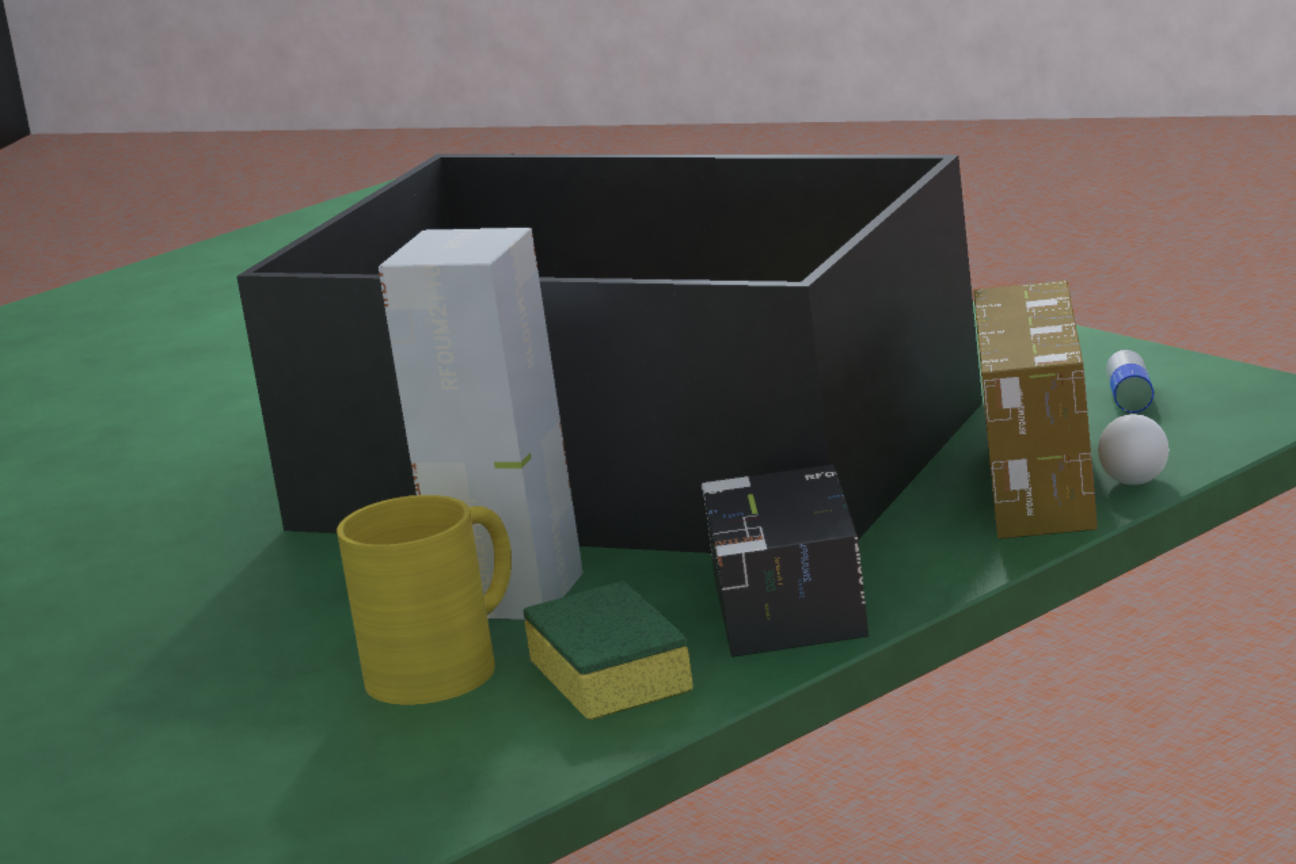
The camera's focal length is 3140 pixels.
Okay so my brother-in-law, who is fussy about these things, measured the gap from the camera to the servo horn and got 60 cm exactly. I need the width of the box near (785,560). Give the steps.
Depth: about 171.8 cm
Opposite edges: (714, 570), (858, 549)
Apparent size = sqrt((858 - 714)^2 + (570 - 549)^2) = 146 px
Physical size = depth * apparent size / focal length = 171.8 * 146 / 3140 = 8.0 cm
